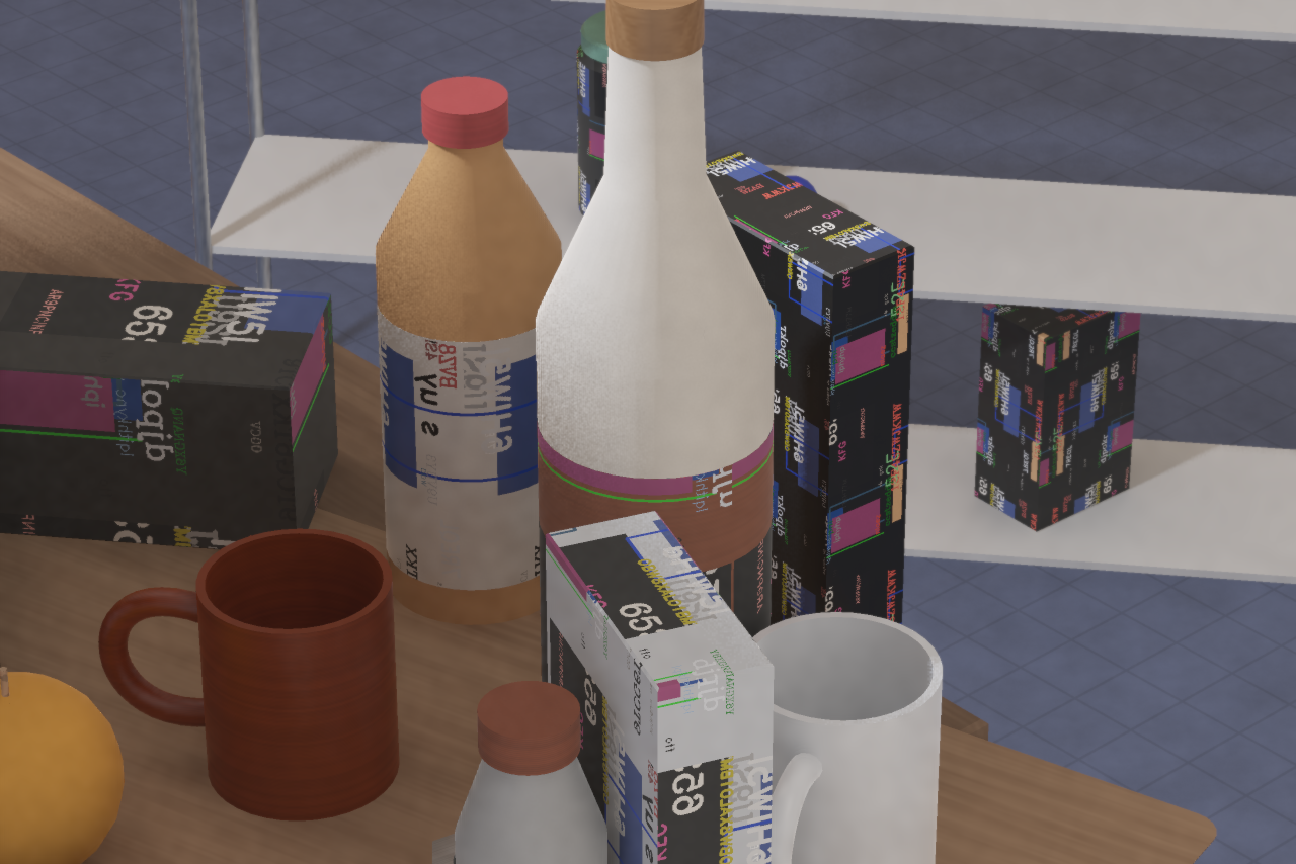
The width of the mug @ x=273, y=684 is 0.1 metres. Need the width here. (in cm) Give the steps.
Real span ≈ 10.0 cm (given)
No estimate is needed, so the answer is 10.0 cm.
